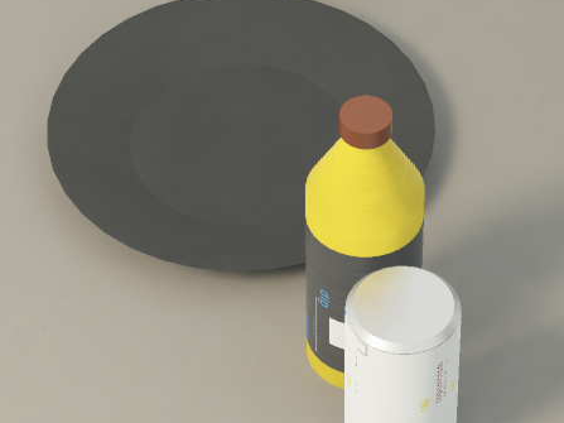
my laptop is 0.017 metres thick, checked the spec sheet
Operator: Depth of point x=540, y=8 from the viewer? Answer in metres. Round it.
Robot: 2.2
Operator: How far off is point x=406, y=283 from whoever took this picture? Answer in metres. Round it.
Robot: 1.9
